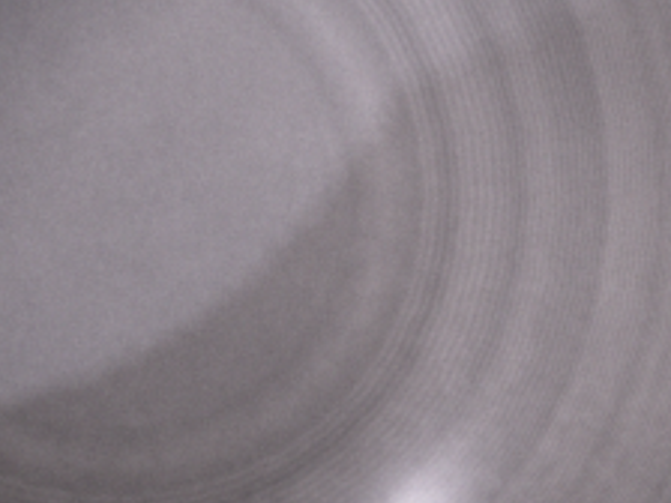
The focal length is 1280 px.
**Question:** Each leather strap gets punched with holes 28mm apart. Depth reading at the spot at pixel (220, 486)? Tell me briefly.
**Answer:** About 196mm from the camera.

